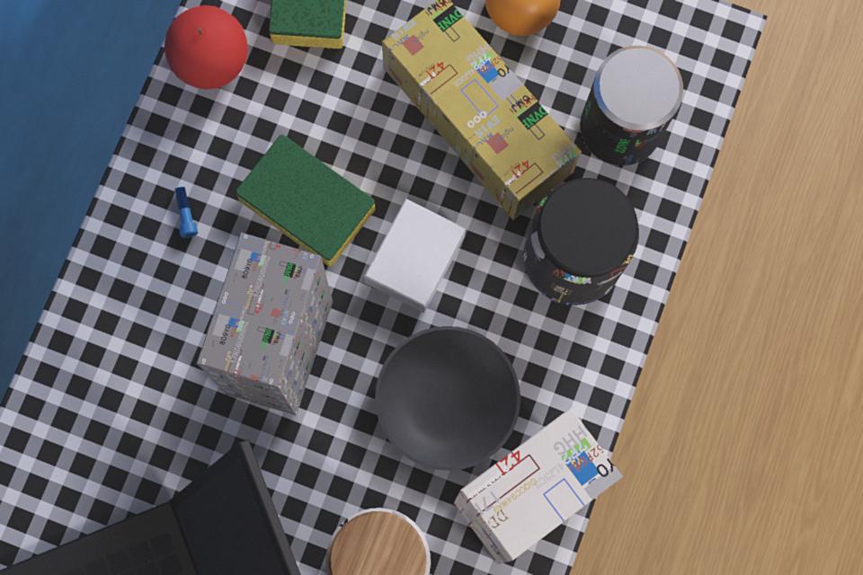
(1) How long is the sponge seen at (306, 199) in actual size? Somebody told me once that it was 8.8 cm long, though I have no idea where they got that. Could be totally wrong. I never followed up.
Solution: About 10.6 cm.
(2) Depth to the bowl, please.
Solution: About 123.8 cm.
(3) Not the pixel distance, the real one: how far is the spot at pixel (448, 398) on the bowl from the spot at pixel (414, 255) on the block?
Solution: About 12.6 cm.
